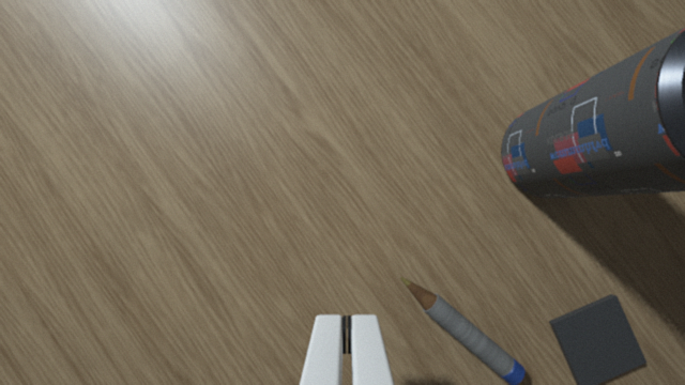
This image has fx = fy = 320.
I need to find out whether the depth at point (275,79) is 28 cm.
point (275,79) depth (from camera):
23.6 cm
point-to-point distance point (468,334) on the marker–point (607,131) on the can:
14.4 cm
